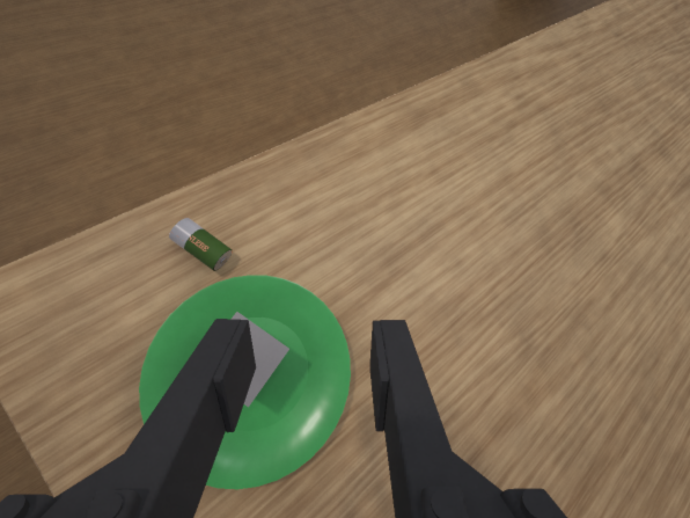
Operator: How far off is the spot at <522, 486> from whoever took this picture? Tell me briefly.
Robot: Estimated at 31.4 cm.
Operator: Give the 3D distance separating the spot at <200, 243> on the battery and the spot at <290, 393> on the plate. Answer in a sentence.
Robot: The distance is about 16 cm.
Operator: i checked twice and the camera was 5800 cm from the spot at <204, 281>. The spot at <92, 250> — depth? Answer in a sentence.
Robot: It's roughly 28.6 cm from the lens.
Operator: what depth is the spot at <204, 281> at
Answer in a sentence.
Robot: 5800 cm can't be right. It looks like about 30.1 cm.
